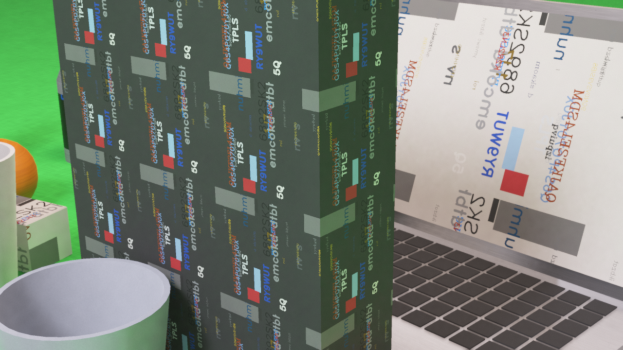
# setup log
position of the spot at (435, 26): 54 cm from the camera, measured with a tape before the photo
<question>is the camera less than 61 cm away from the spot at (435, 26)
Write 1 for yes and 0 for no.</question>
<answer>1</answer>
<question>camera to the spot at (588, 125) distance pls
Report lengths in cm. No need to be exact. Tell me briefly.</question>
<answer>That's 46 cm.</answer>
